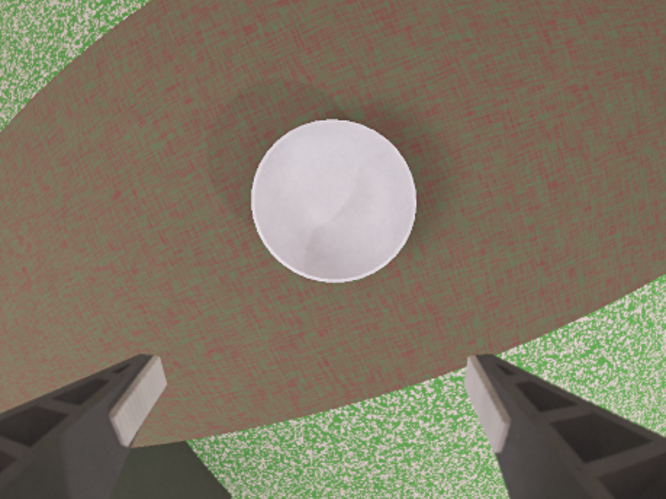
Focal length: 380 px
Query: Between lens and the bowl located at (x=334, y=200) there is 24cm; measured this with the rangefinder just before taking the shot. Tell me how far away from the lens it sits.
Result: 24cm
